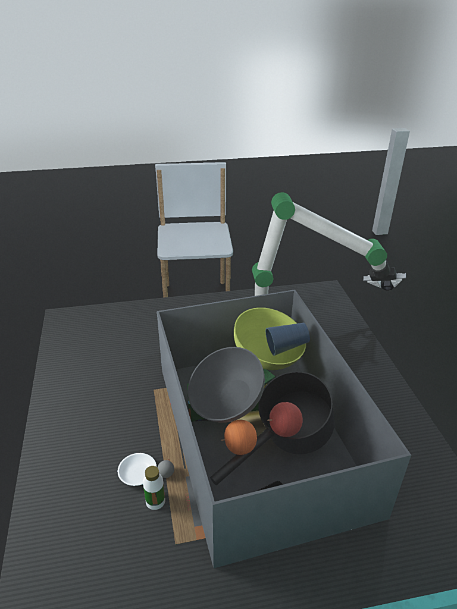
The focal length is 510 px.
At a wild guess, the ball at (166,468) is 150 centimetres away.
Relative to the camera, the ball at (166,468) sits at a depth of 117.1 centimetres.
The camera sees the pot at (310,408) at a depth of 124.1 centimetres.
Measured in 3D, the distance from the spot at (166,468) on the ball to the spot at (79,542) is 23.4 centimetres.
